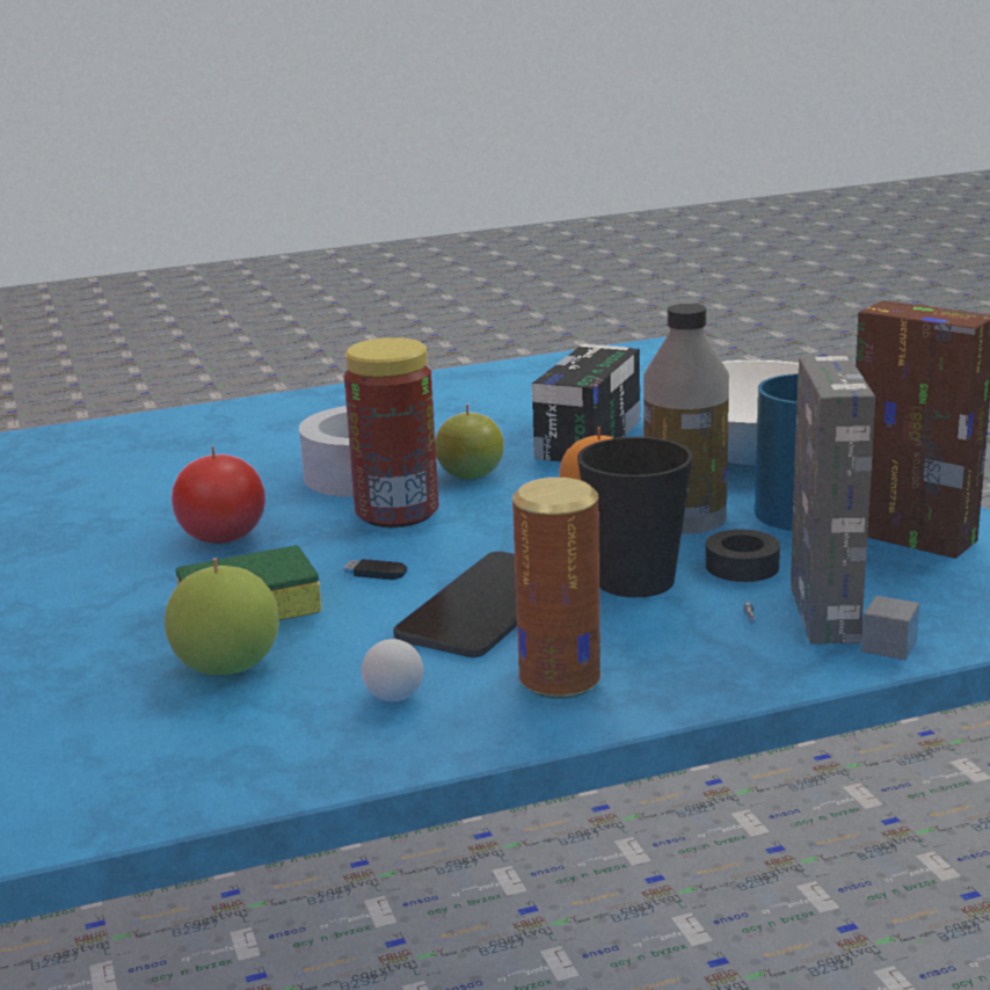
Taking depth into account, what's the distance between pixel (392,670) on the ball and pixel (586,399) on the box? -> 45.3 cm
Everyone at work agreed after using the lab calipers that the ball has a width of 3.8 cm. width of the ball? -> 3.8 cm
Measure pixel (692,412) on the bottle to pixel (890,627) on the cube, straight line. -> 25 cm
